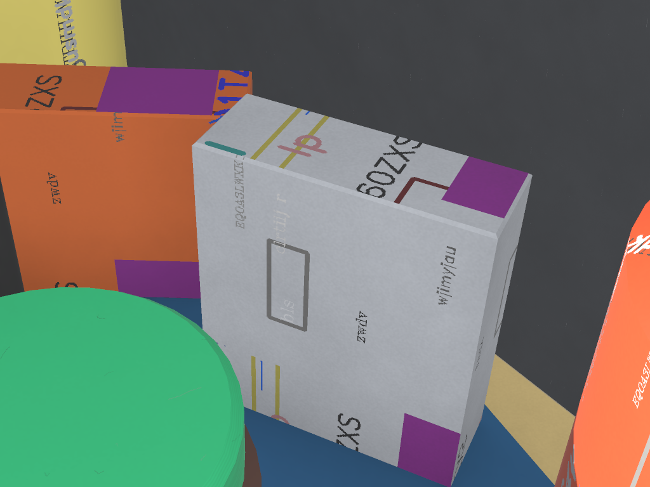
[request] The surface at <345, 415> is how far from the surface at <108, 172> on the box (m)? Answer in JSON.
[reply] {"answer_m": 0.099}
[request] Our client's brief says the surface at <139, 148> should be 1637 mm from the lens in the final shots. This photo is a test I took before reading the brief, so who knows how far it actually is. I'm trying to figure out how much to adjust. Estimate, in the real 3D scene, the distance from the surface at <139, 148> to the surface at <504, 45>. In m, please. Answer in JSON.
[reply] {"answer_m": 0.436}
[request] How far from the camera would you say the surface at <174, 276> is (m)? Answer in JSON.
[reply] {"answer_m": 0.315}
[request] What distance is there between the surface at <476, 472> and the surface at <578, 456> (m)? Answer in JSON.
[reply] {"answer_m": 0.102}
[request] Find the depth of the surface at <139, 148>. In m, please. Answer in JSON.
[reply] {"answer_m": 0.284}
